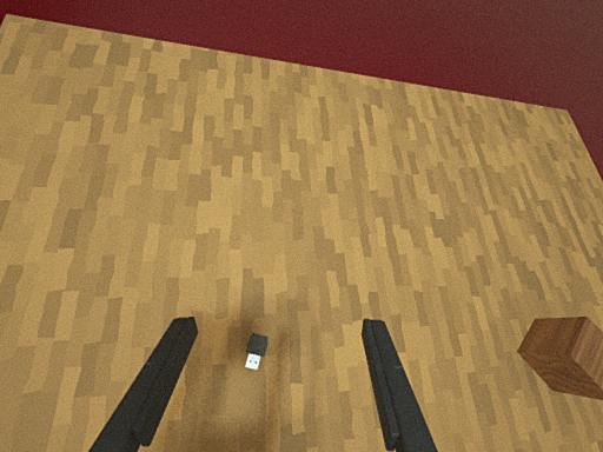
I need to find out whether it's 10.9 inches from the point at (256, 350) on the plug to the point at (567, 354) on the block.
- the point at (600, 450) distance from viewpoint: 12.8 inches
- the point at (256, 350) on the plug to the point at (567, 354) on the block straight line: 13 inches
